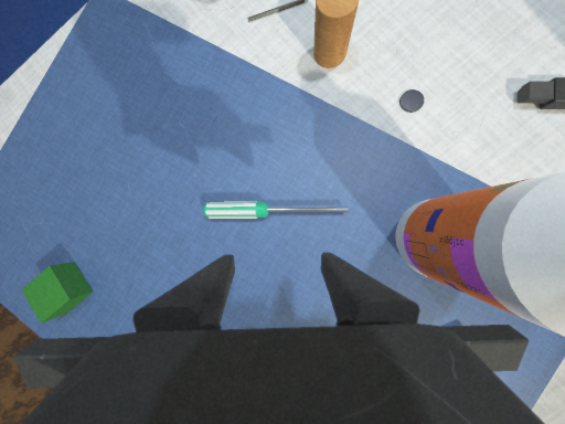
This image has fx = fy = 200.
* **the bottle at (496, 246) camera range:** 3 inches
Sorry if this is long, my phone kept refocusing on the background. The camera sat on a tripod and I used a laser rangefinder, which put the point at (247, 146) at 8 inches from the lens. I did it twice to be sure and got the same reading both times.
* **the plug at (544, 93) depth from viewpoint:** 7 inches
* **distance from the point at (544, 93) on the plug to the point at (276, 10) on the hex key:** 10 inches
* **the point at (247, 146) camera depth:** 8 inches
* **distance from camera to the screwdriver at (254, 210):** 7 inches
